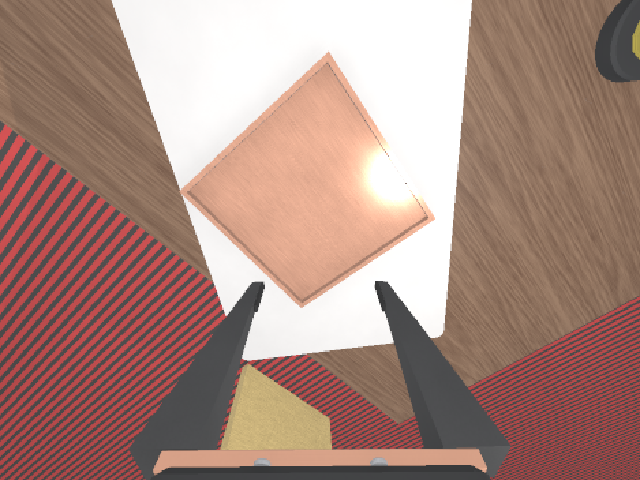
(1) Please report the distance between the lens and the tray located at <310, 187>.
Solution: 359 millimetres
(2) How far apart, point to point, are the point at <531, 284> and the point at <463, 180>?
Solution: 227 millimetres
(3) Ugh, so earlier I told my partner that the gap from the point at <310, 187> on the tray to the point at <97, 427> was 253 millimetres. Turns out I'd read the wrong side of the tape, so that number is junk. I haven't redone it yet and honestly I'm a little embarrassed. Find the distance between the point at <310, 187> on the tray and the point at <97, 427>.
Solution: 2374 millimetres
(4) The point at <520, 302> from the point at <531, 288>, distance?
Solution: 29 millimetres
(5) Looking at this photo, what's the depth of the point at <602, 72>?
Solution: 314 millimetres
